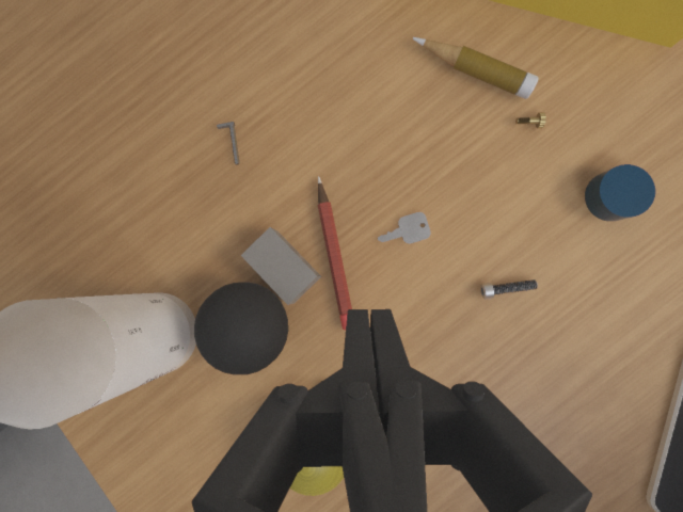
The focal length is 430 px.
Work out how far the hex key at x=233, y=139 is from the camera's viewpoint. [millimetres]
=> 353 mm
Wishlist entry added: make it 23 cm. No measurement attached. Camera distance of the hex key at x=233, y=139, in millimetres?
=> 353 mm
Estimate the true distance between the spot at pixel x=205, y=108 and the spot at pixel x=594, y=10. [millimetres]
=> 312 mm
